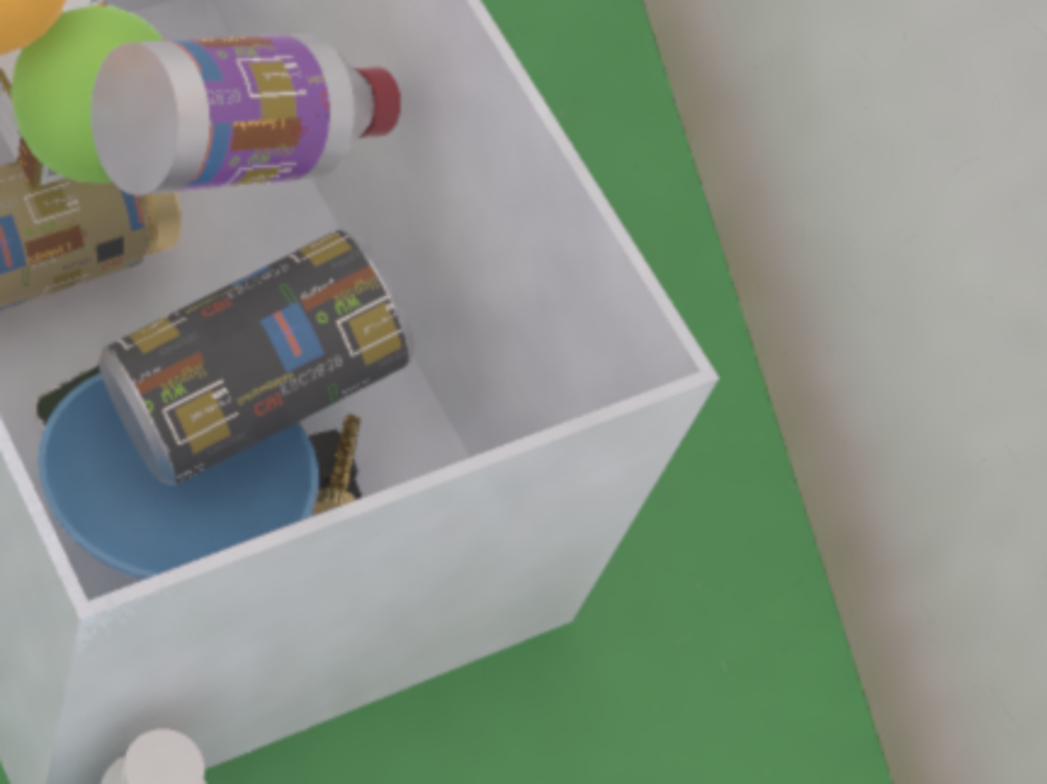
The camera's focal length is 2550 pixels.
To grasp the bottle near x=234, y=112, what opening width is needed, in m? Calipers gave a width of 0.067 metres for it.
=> 0.067 metres
